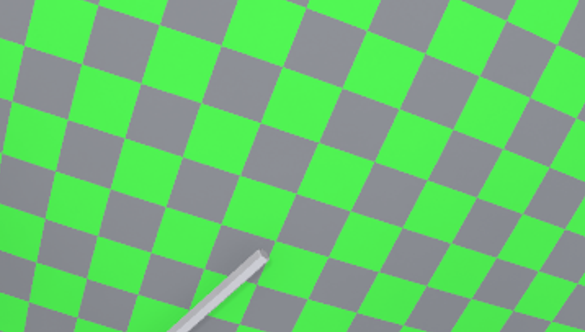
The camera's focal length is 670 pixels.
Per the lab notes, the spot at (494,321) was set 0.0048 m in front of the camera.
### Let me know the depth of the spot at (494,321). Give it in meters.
That 0.0048 m doesn't fit this picture. I'd estimate 0.161 m.

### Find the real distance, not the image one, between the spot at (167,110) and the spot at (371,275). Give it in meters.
~0.06 m

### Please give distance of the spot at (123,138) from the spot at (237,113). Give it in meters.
~0.024 m

